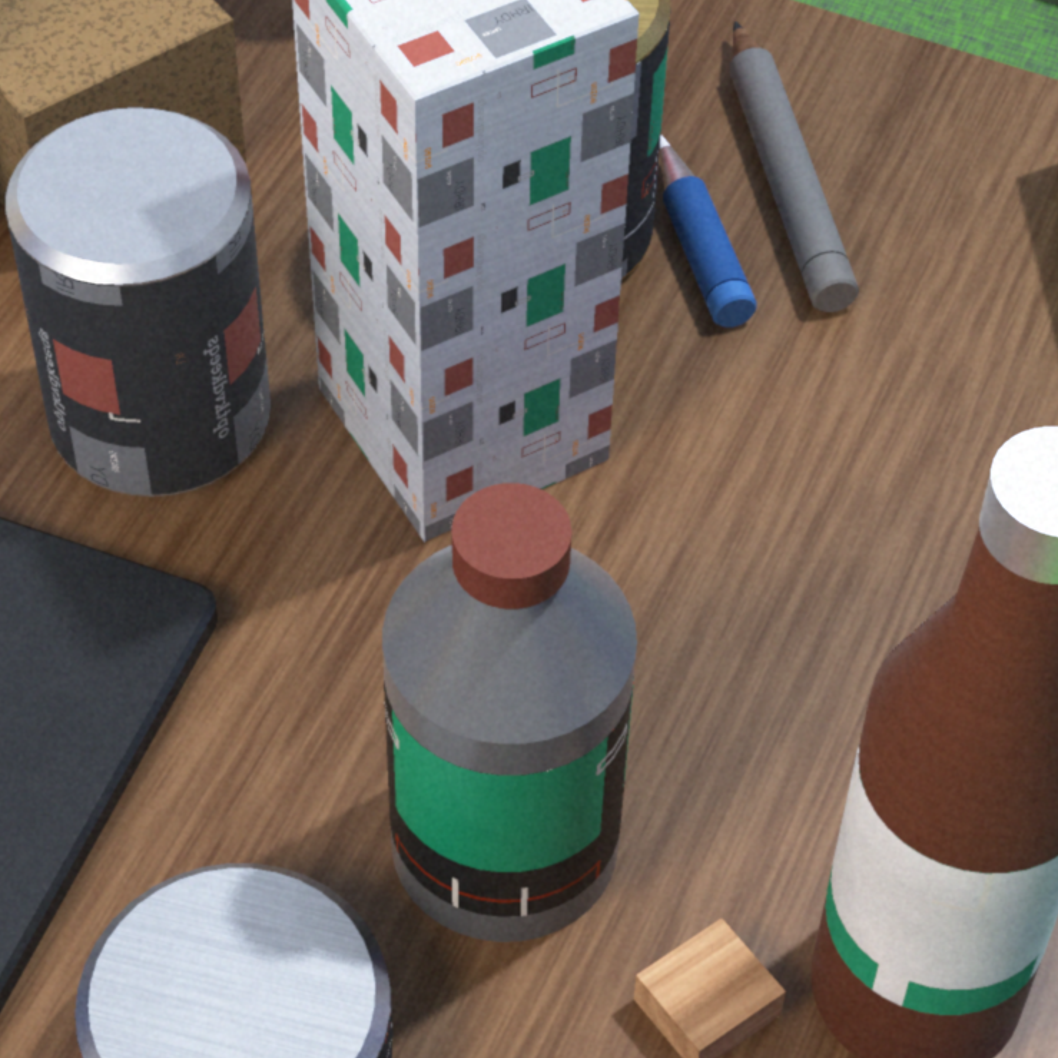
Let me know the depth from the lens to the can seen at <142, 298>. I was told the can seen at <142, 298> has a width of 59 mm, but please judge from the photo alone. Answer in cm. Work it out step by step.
Actual size ≈ 7.1 cm
Opposite edges: (29, 324), (258, 279)
Size in the image = √((258 − 29)² + (324 − 279)²) = 233 px
Focal length ≈ 2600 px
Depth = focal length × actual size / size in the image = 2600 × 7.1 / 233 = 79.2 cm
